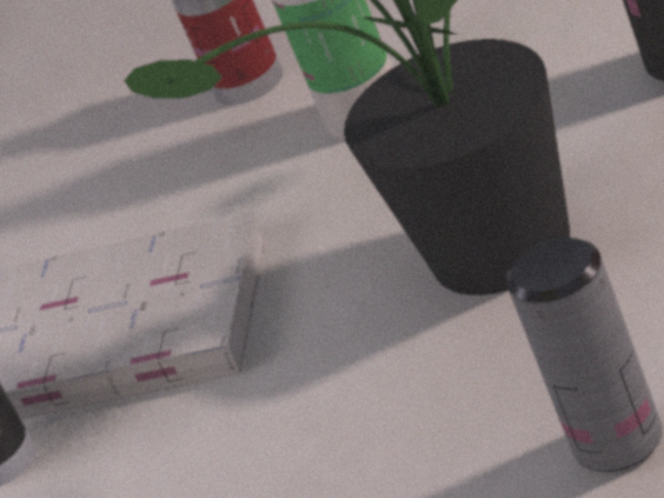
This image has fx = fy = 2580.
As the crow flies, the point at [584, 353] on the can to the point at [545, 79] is 0.24 m.
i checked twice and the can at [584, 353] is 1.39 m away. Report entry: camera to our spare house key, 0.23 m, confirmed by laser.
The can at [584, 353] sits 1.39 m from the camera.
